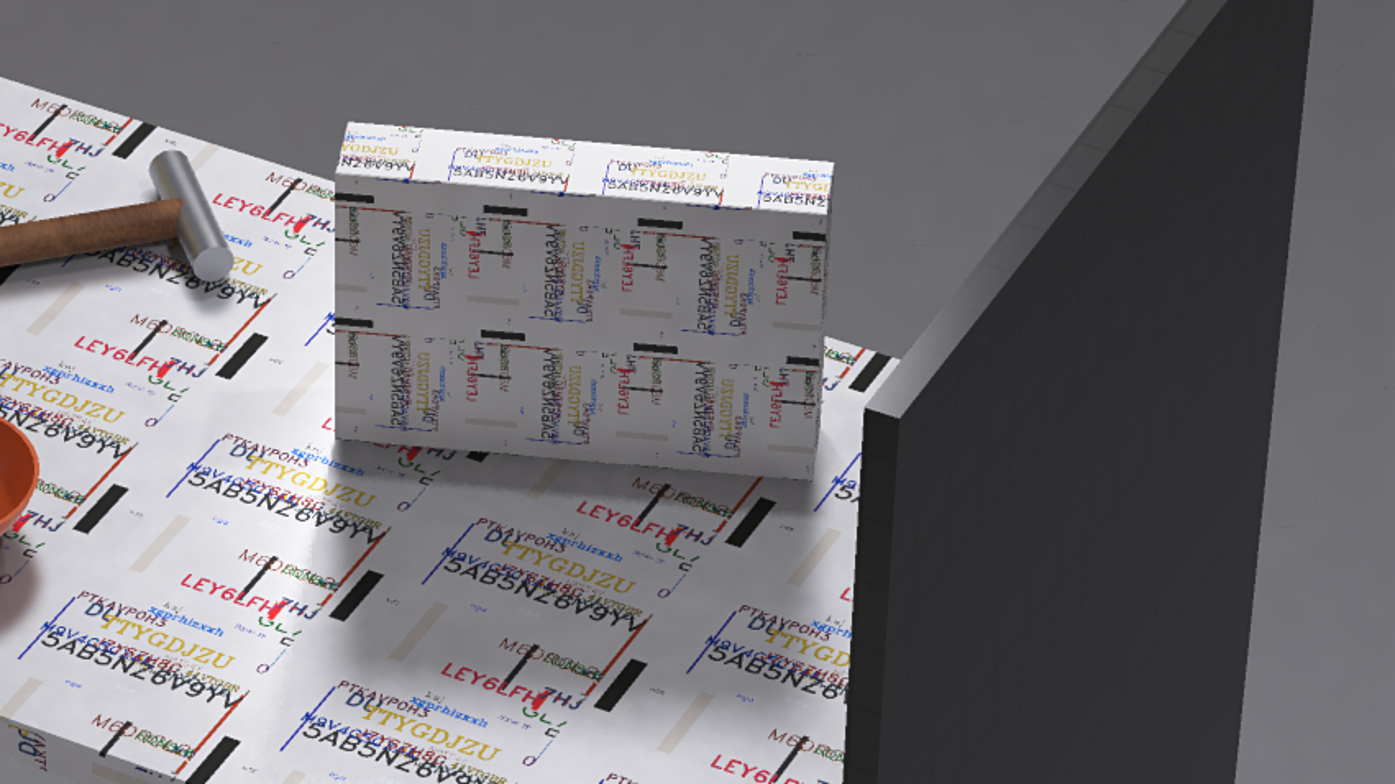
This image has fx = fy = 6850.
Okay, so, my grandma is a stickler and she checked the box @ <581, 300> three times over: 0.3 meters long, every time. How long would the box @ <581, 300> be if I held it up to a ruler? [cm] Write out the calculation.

Real span = 30.0 cm (from the question)
Answer: 30.0 cm
